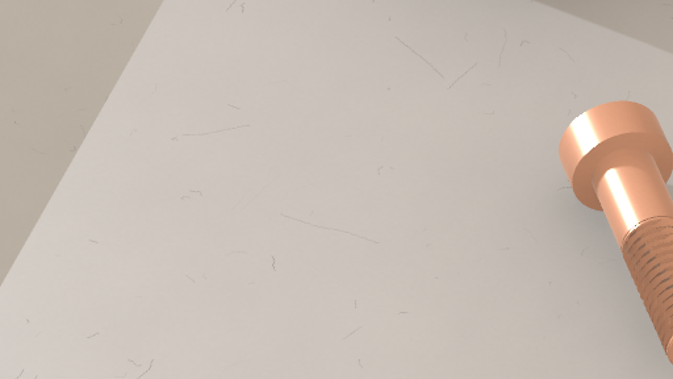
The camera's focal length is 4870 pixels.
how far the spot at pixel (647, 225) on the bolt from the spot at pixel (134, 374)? ~91 mm
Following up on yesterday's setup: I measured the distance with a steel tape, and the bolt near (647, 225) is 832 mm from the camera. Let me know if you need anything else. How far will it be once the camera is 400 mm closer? 432 mm
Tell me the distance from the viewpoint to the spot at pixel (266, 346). ~834 mm
